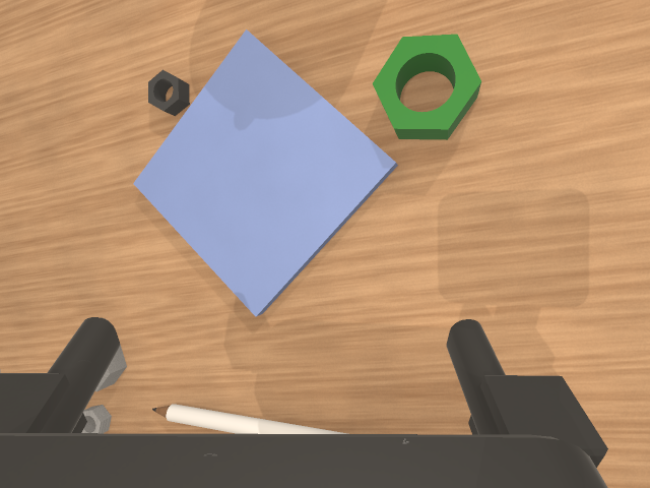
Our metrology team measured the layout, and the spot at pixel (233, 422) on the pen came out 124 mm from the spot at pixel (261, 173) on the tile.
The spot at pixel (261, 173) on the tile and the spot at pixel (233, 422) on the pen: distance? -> 124 mm
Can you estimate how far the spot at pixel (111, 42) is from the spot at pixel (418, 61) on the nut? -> around 173 mm
